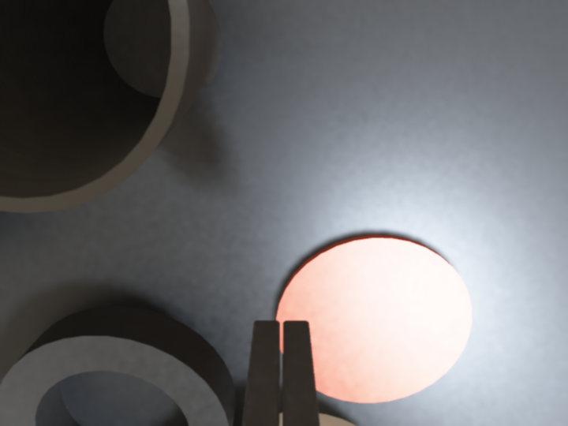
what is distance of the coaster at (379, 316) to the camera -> 8 in
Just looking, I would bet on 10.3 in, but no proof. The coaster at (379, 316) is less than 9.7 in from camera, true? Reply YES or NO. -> YES
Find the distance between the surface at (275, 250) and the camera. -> 7.7 in
